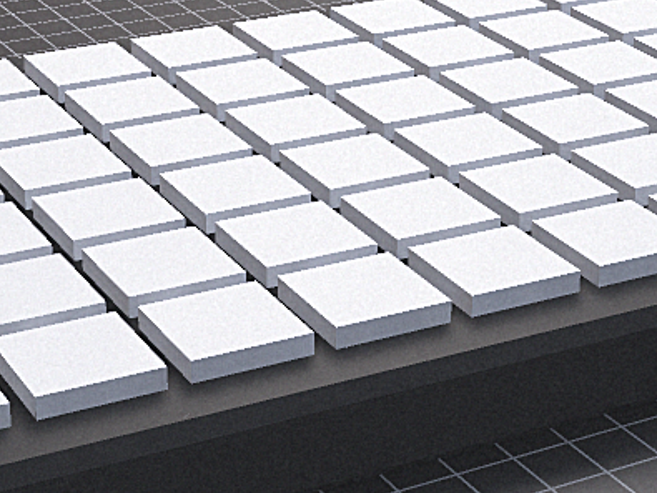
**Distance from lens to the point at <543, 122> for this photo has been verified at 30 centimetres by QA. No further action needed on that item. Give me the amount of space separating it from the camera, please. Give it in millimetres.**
It's 300 millimeters away.

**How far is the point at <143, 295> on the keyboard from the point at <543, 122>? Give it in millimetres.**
It comes to 81 millimeters.

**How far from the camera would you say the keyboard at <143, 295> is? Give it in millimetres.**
246 millimeters.

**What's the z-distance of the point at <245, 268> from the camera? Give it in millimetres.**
259 millimeters from the camera.

